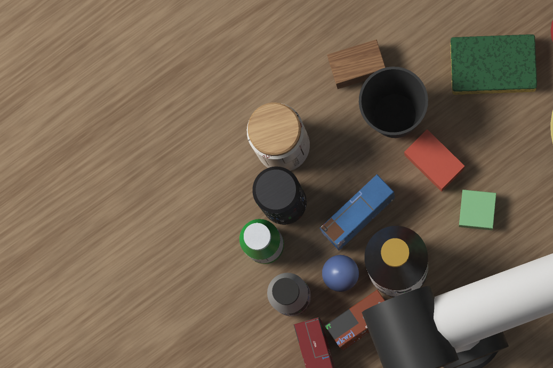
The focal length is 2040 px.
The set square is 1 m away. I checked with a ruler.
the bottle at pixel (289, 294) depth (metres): 2.28
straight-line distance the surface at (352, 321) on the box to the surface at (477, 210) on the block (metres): 0.21
